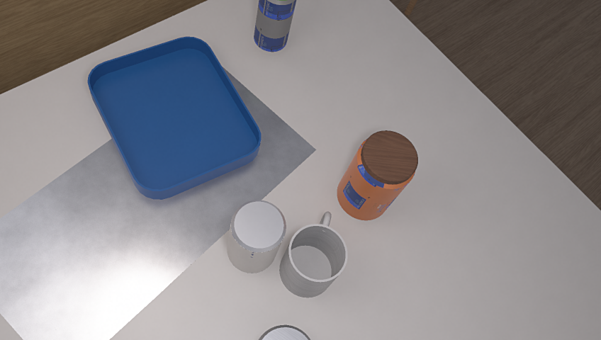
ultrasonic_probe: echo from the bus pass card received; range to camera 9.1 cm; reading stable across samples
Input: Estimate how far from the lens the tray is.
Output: 87.5 cm
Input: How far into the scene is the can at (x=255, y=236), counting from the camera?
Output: 69.6 cm
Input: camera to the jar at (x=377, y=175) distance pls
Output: 72.5 cm
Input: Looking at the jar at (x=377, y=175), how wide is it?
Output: 8.3 cm
